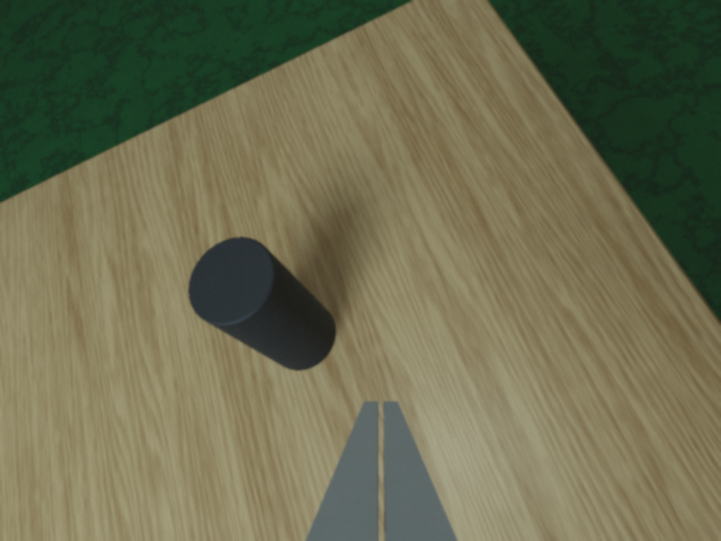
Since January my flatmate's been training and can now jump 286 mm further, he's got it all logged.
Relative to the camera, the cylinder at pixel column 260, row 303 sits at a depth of 216 mm.
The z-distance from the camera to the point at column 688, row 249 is 887 mm.
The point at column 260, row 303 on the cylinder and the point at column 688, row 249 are 893 mm apart.
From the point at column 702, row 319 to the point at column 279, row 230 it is 231 mm.
